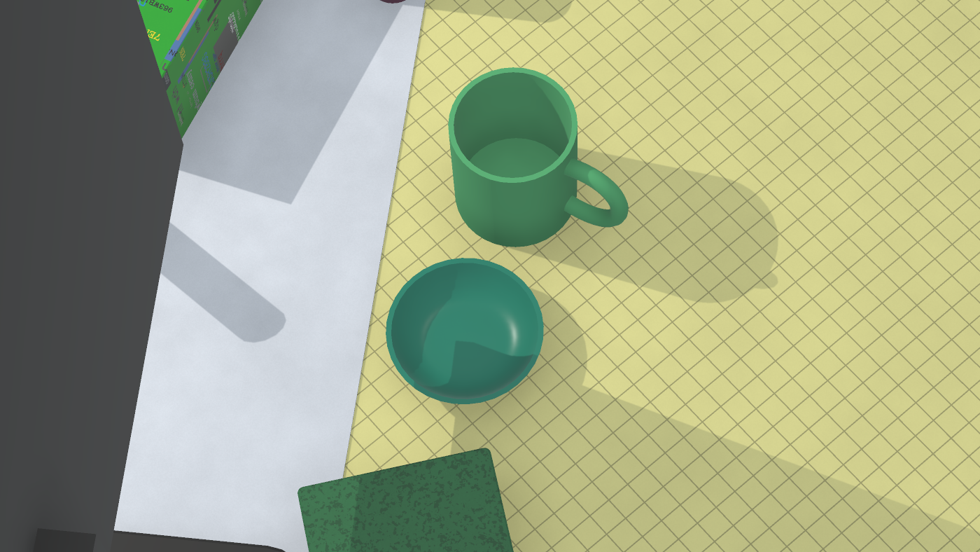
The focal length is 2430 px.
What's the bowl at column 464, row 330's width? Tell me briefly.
Around 0.09 metres across.

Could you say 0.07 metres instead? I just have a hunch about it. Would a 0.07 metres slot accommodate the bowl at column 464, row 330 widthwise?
Nope.

